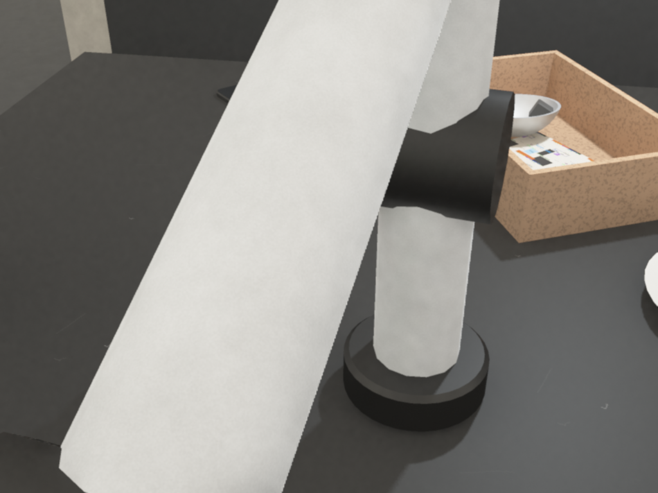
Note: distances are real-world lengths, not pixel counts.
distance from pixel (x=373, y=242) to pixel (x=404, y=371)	23.1 cm
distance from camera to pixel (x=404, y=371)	55.4 cm
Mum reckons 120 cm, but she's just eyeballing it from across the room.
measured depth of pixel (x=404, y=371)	55.4 cm
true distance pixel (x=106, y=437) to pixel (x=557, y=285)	57 cm
